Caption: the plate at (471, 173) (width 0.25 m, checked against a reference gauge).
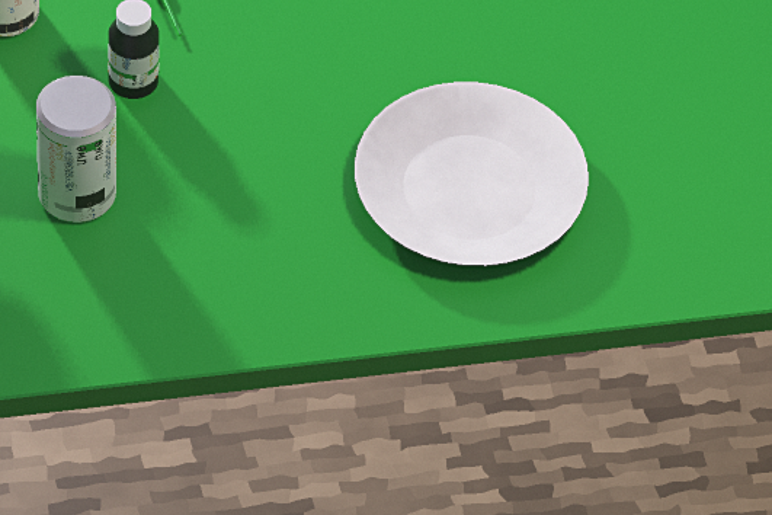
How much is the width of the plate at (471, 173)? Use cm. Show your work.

Actual span ≈ 25.0 cm (as stated)
Answer: 25.0 cm
